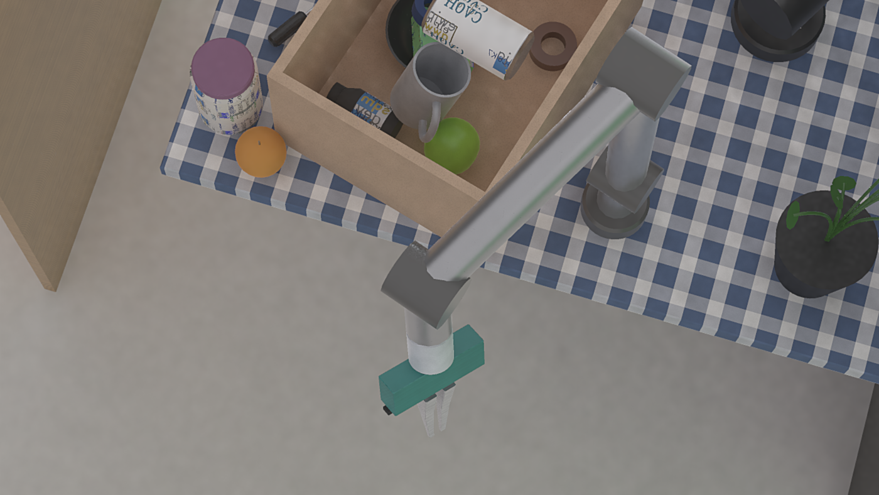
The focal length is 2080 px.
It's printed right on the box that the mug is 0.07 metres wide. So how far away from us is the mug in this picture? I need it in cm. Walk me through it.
Real size ≈ 7.0 cm (given)
Edges: (403, 72), (452, 105)
Apparent size = sqrt((452 - 403)^2 + (105 - 72)^2) = 59 px
Depth = focal length * real size / apparent size = 2080 * 7.0 / 59 = 246.8 cm
